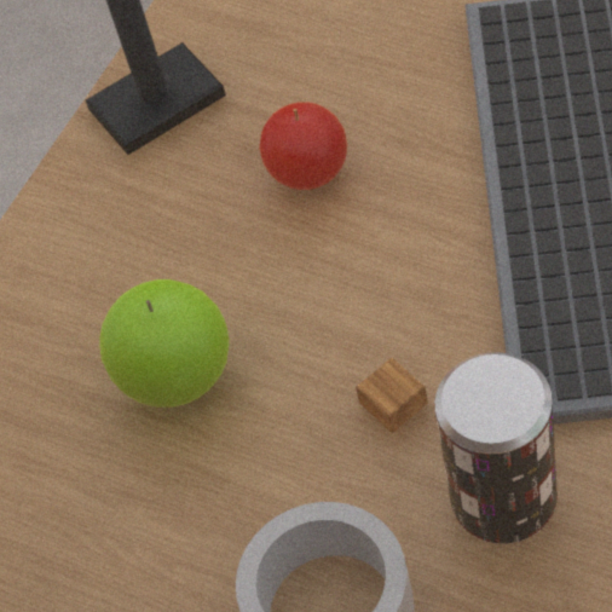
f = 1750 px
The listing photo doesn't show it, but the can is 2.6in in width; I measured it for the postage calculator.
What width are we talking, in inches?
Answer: 2.6in
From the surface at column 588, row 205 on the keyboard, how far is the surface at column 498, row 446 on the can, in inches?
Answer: about 11in
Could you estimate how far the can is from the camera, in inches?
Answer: about 39.6in
